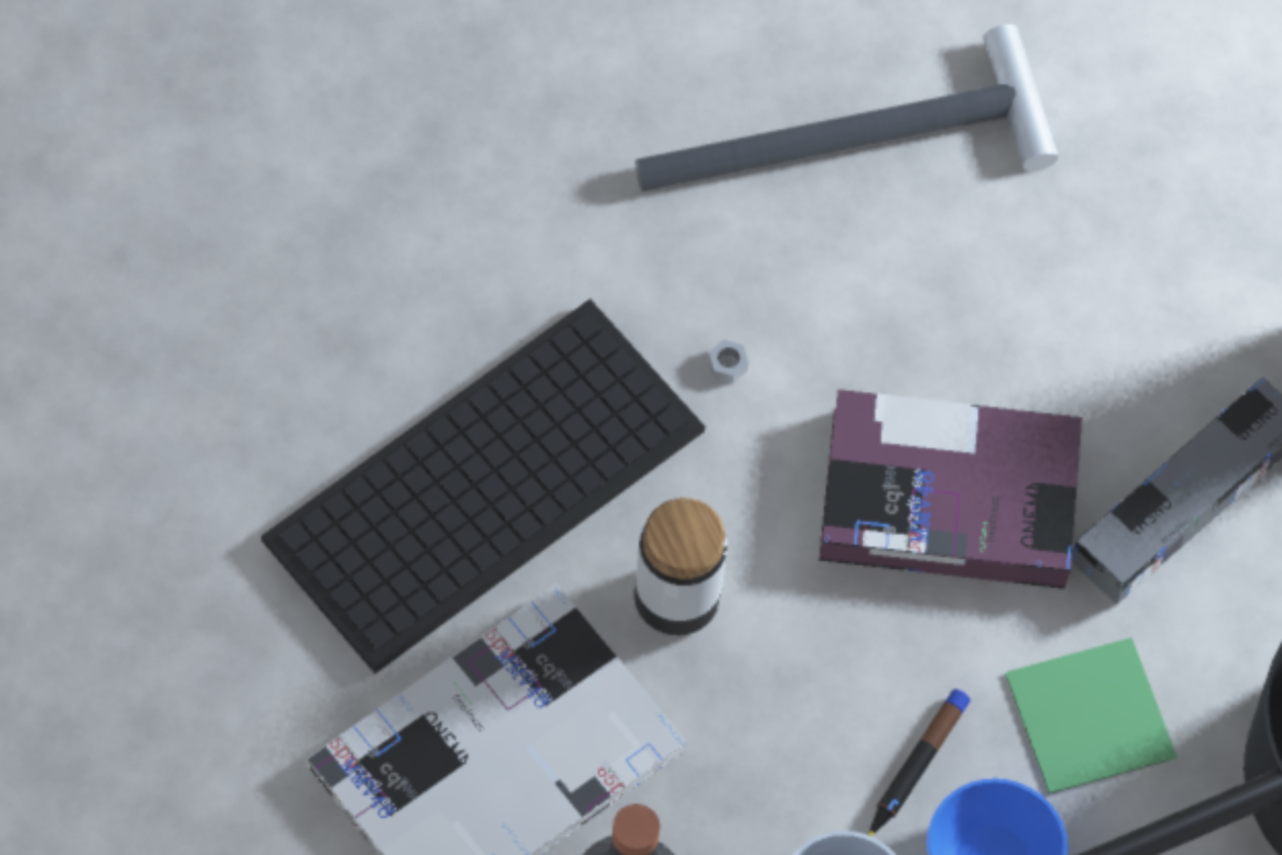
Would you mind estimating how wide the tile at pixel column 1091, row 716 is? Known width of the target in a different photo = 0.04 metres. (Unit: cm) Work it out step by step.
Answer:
Depth: about 363.2 cm
Edge pixels: (1030, 735), (1151, 695)
Span in the image = sqrt((1151 - 1030)^2 + (735 - 695)^2) = 127 px
Focal length: about 5200 px
Physical span = depth * span in the image / focal length = 363.2 * 127 / 5200 = 8.9 cm
